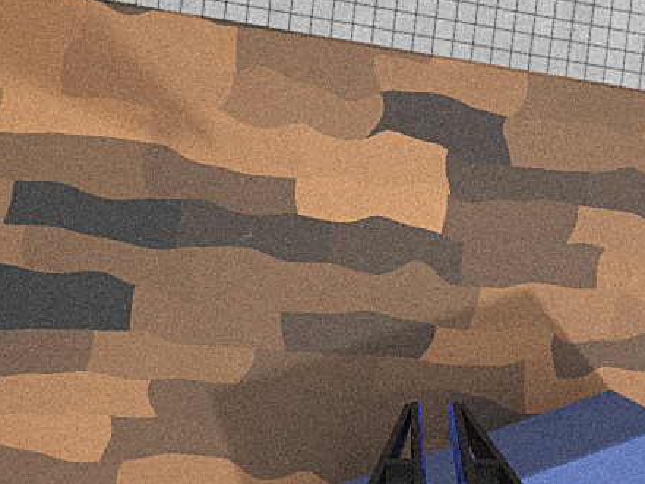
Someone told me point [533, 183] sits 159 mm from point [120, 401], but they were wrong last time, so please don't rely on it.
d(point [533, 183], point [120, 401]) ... 182 mm
